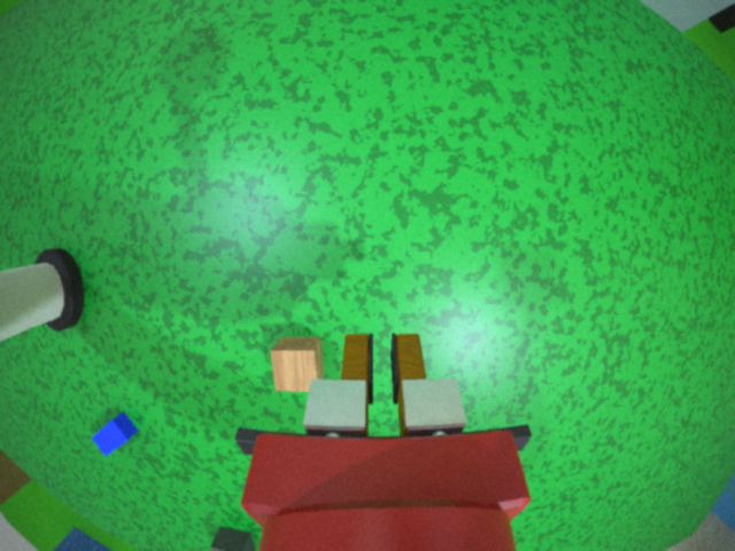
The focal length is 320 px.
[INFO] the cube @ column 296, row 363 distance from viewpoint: 22 centimetres.
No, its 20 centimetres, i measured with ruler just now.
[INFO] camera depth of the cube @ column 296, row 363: 20 centimetres.
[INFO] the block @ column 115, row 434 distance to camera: 22 centimetres.
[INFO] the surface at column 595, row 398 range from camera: 23 centimetres.
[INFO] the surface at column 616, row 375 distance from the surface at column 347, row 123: 32 centimetres.
